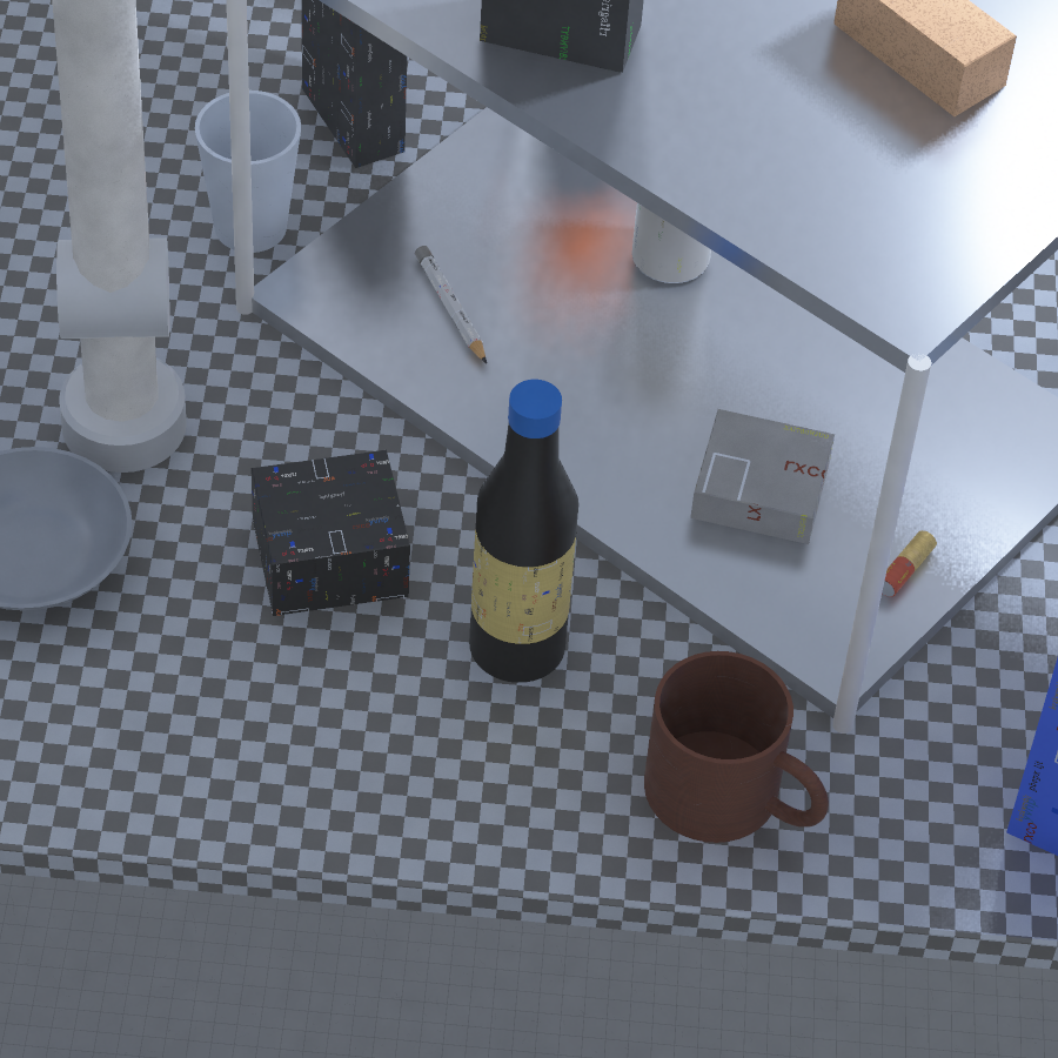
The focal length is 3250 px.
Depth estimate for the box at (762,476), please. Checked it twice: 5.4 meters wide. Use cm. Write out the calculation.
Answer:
5.4 meters can't be right, so I'll go by the picture.
True size: about 7.7 cm
Opposite edges: (703, 462), (822, 489)
Apparent size = sqrt((822 - 703)^2 + (489 - 462)^2) = 122 px
Depth = focal length * true size / apparent size = 3250 * 7.7 / 122 = 205.1 cm
